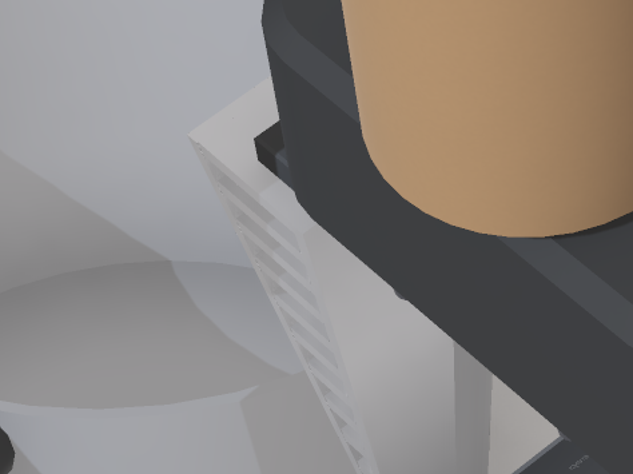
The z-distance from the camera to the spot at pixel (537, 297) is 409 mm.
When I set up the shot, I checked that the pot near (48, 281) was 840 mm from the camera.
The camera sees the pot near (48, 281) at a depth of 840 mm.
